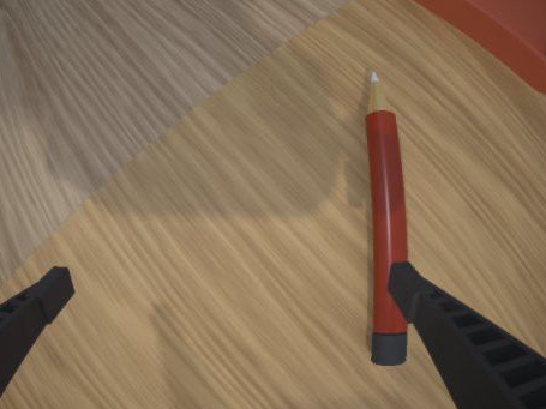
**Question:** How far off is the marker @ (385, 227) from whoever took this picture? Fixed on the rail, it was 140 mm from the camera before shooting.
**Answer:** 140 mm.

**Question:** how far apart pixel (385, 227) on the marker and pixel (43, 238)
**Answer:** 174 mm.

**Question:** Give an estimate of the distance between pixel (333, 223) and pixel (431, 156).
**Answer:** 65 mm.

